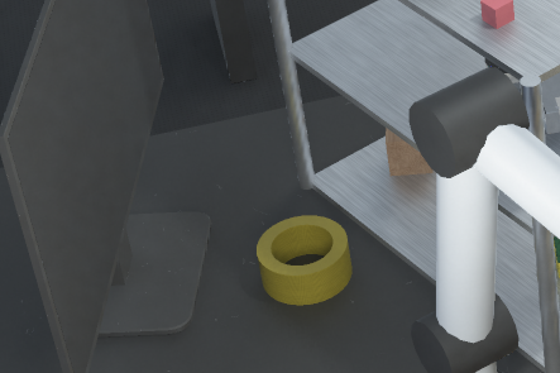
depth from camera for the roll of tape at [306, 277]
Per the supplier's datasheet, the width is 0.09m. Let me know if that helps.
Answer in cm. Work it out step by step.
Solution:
True size ≈ 9.0 cm (your figure)
Opposite edges: (259, 267), (349, 252)
Size in pixels = √((349 − 259)² + (267 − 252)²) = 91 px
Focal length ≈ 2040 px
Depth = focal length × true size ÷ size in pixels = 2040 × 9.0 ÷ 91 = 201.8 cm
